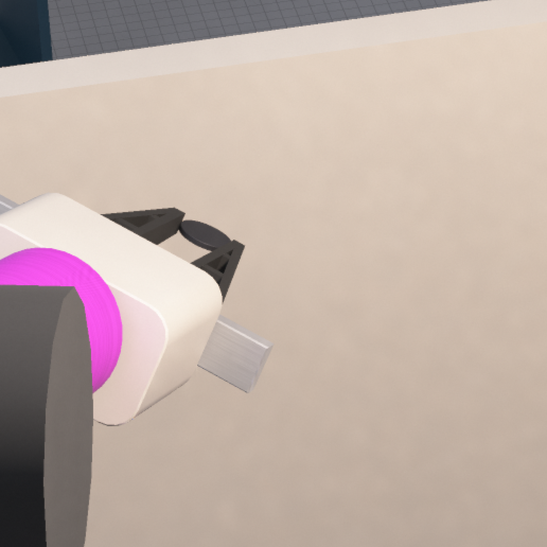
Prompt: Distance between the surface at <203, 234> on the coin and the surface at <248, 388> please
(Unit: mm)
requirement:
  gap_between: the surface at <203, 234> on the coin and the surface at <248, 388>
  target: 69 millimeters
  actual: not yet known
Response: 97

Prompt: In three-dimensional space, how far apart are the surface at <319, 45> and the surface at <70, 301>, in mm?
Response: 618

